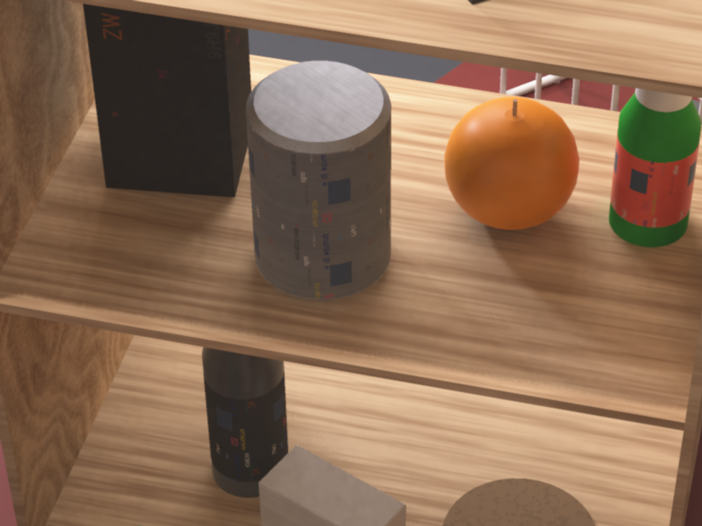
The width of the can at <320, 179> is 7cm.
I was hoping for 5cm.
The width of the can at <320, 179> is 7cm.
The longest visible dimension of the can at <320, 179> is 13cm.
